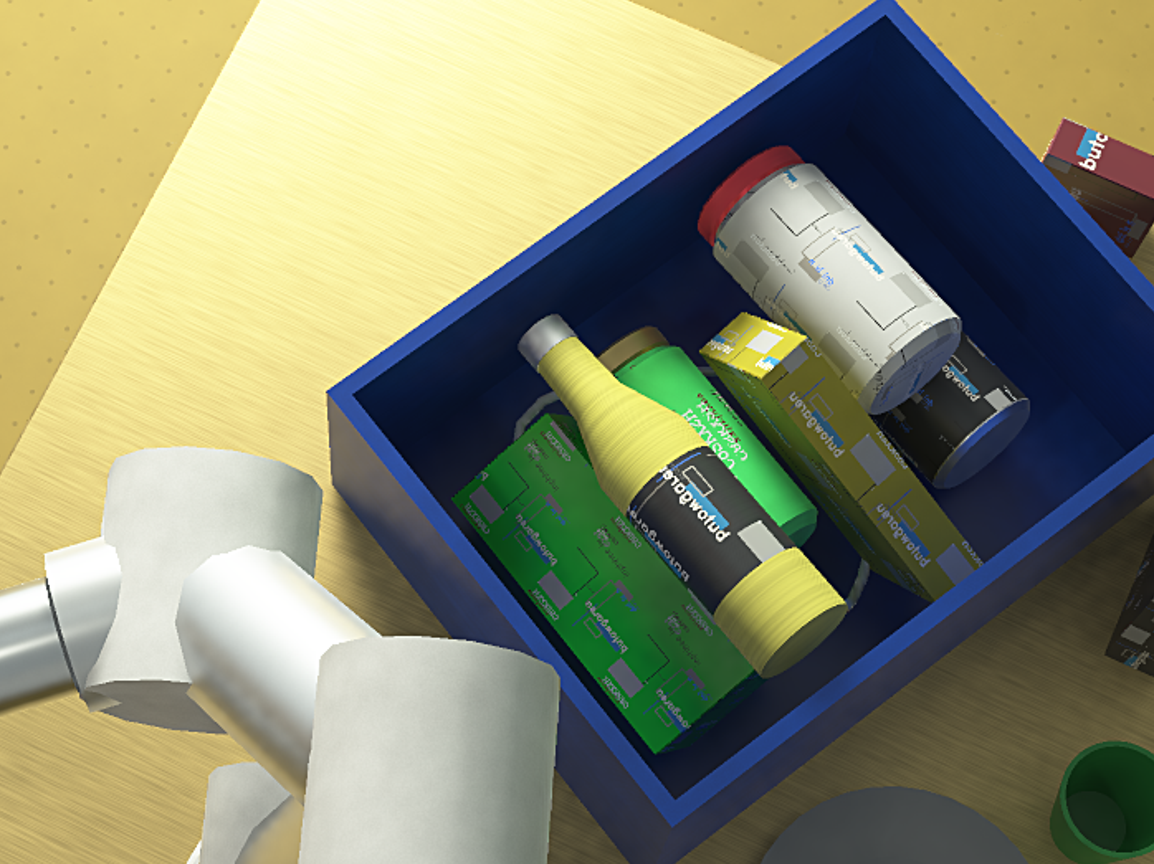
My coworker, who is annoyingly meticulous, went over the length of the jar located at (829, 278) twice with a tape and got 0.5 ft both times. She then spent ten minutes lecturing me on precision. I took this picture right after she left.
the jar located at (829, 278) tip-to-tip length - 0.5 ft.
